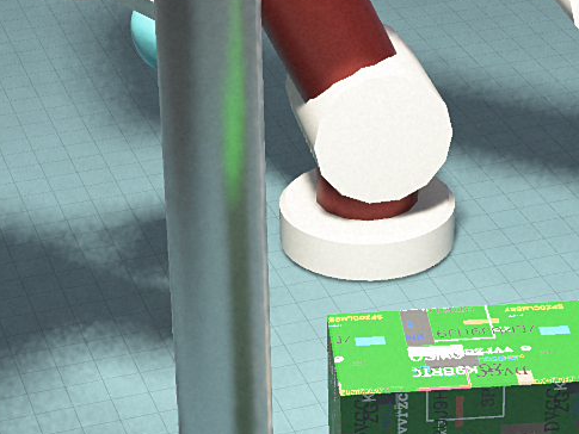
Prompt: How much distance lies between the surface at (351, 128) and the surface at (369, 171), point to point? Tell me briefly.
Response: roughly 3.4 cm

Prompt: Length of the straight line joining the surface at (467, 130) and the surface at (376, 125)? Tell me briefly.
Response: Estimated: 25.5 cm.

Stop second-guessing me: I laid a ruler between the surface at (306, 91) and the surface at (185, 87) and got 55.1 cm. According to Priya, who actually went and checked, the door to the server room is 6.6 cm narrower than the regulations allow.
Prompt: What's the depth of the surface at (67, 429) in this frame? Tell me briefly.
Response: 127.7 cm from the camera.

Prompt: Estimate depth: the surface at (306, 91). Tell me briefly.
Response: The camera is 139.4 cm from the surface at (306, 91).

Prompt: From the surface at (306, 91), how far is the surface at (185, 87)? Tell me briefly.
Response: According to the information above, 55.1 cm.

